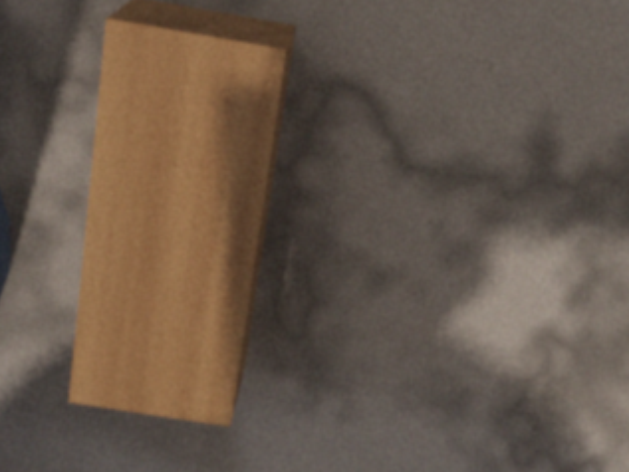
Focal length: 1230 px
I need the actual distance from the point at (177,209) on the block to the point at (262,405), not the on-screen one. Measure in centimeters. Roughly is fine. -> 4
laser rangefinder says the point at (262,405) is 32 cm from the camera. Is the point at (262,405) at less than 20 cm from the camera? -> Nope.
